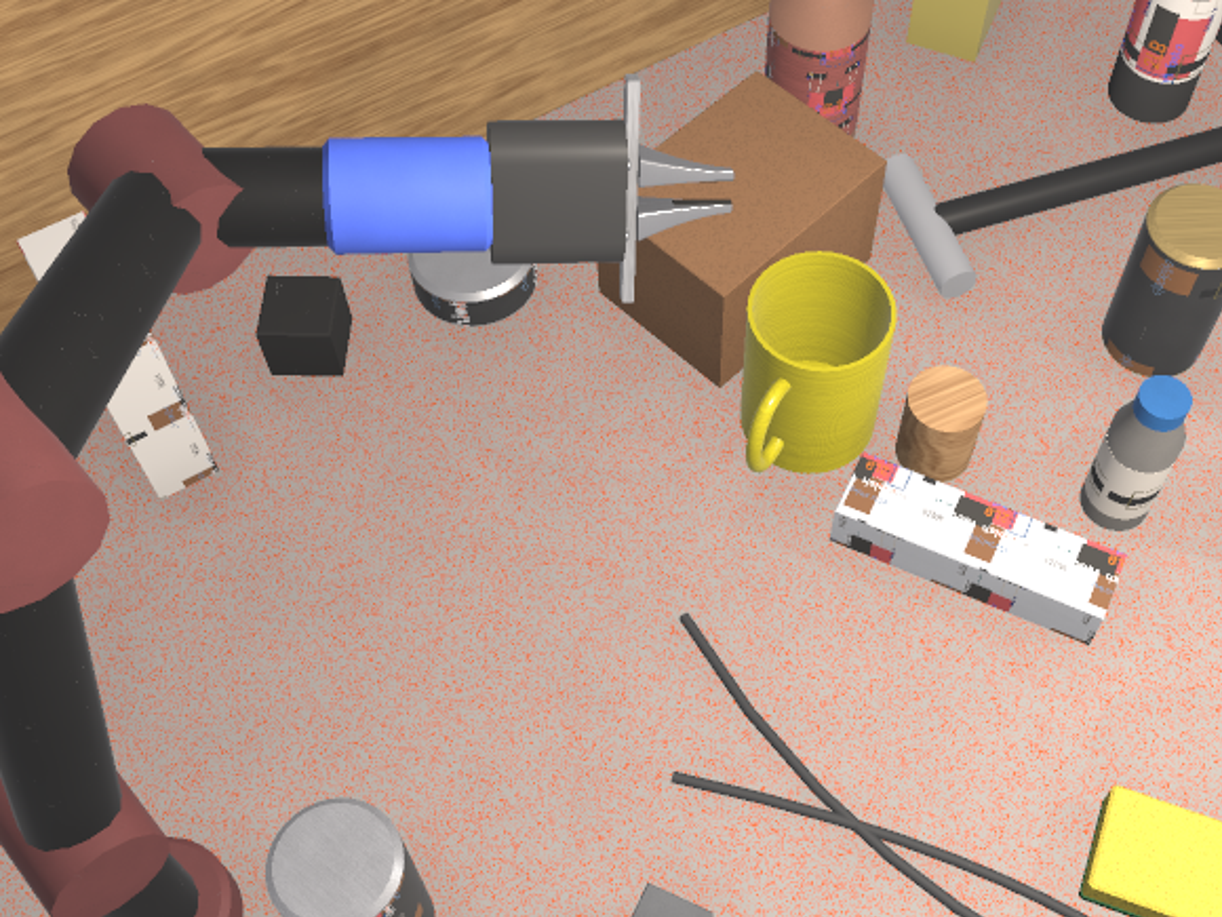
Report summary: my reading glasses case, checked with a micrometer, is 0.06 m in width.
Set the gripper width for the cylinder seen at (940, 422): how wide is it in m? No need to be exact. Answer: 0.05 m
